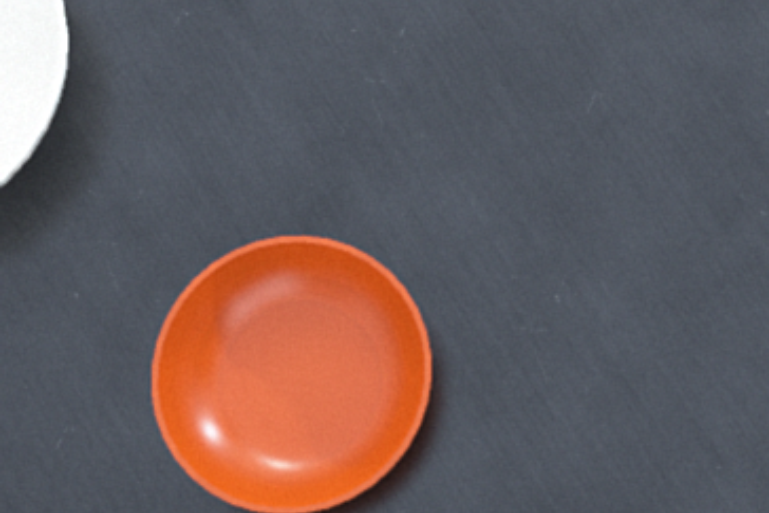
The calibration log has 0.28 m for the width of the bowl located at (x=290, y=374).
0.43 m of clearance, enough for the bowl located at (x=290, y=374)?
Yes
